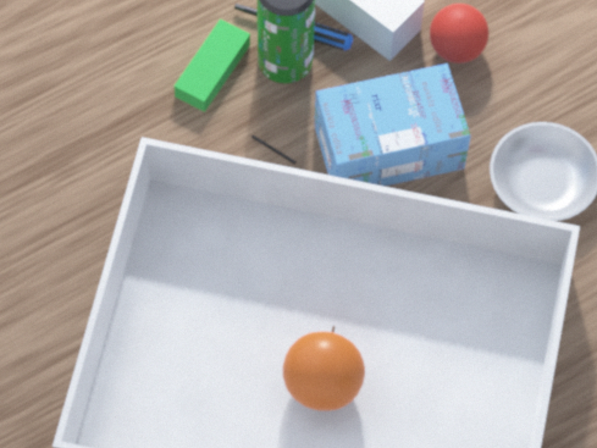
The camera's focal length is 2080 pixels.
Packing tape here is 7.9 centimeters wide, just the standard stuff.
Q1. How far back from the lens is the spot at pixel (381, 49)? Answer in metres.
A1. about 2 meters

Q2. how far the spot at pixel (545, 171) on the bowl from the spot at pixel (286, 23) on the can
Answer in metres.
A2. about 0.28 meters

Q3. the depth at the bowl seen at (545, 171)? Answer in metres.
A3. about 1.95 meters

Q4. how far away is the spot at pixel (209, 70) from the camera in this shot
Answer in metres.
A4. about 1.97 meters

